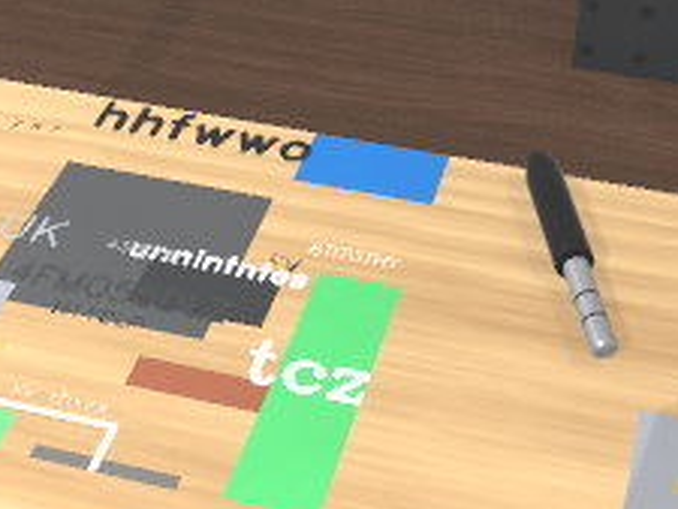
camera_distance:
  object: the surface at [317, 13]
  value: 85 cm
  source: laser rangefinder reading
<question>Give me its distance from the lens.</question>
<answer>85 cm</answer>
